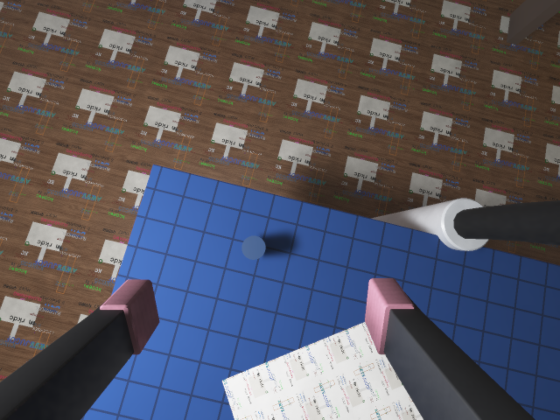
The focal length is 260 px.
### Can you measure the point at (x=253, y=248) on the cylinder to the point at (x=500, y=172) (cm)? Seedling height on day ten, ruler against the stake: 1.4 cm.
139.5 cm.

